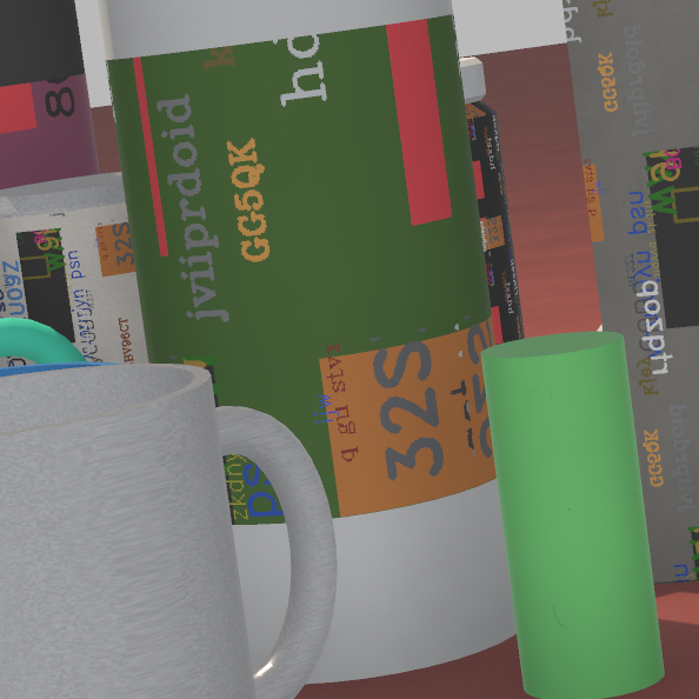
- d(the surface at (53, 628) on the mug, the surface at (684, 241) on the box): 262 millimetres.
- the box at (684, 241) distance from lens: 683 millimetres.
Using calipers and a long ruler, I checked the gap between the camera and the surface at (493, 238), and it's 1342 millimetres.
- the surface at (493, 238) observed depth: 1342 millimetres.
